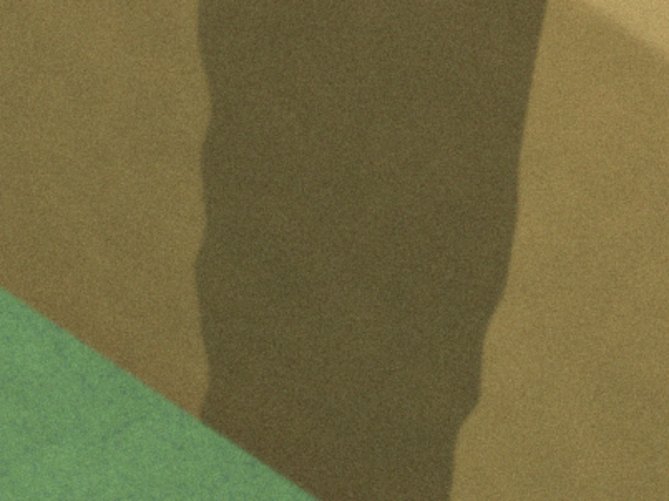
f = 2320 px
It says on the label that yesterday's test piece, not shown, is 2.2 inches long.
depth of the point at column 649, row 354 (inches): 38.1
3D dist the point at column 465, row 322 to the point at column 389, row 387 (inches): 3.9
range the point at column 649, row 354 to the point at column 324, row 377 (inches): 9.4
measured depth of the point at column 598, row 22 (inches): 33
